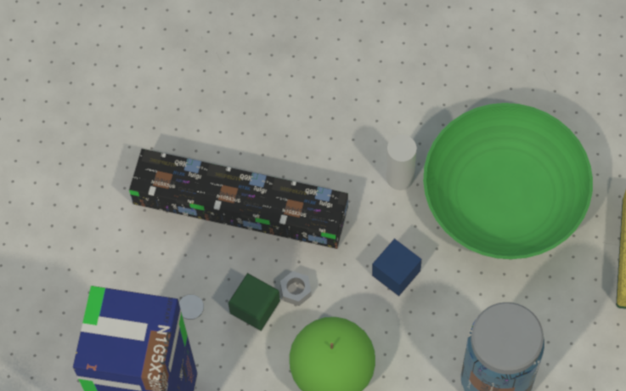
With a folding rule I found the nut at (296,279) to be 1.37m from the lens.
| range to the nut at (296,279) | 1.37m |
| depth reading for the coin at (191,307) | 1.37m |
